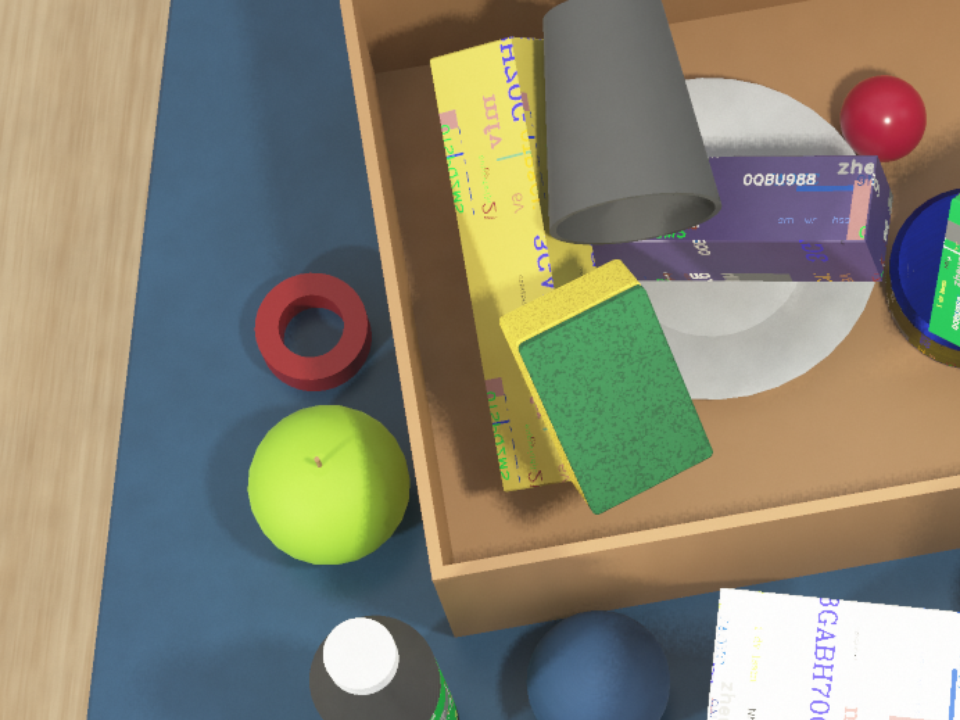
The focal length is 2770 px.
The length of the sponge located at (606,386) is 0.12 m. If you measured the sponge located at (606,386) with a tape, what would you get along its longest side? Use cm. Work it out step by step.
Real size = 12.0 cm (given)
Answer: 12.0 cm
